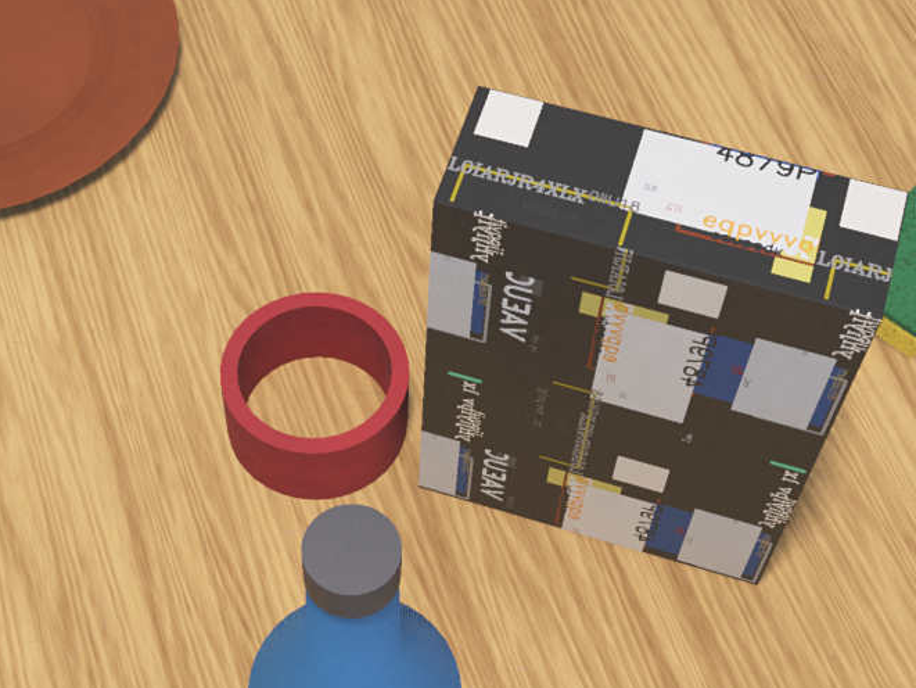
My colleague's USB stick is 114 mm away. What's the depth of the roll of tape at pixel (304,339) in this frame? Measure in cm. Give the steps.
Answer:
Actual span ≈ 9.0 cm
Opposite edges: (222, 396), (408, 396)
Span in pixels = 408 − 222 = 186 px
Focal length ≈ 1700 px
Distance = focal length × actual span / span in pixels = 1700 × 9.0 / 186 = 82.3 cm
